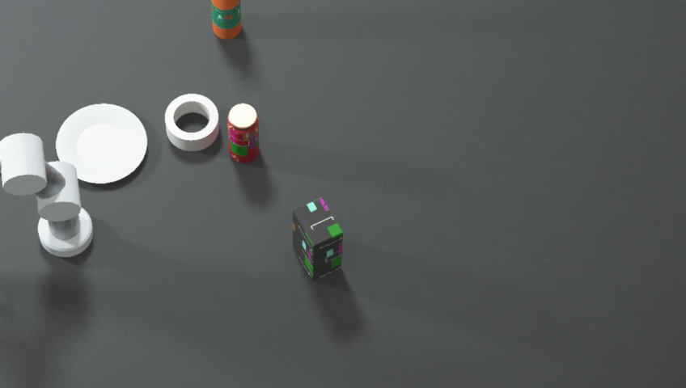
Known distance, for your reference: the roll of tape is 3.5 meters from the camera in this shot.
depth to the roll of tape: 3.5 meters
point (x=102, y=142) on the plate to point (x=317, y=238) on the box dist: 0.43 meters
